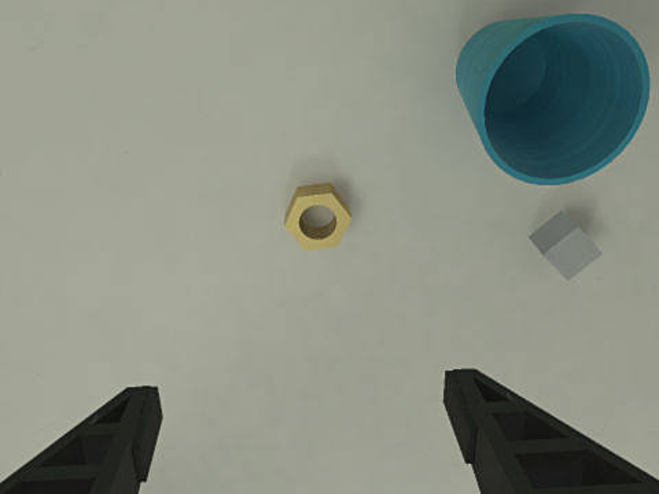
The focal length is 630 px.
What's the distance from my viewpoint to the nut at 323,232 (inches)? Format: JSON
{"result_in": 13.9}
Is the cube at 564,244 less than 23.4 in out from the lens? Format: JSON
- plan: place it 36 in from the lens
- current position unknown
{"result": true}
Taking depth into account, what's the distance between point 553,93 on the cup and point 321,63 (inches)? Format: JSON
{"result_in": 4.6}
